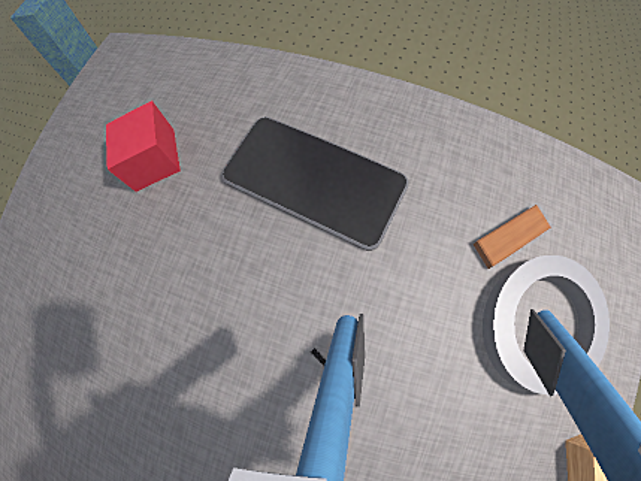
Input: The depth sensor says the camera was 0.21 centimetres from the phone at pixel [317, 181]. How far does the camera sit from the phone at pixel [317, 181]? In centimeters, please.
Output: It looks closer to 28.3 centimetres, so I'd double-check that 0.21 centimetres.
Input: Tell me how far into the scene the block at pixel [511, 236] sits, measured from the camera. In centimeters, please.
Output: Approx. 25.3 centimetres.
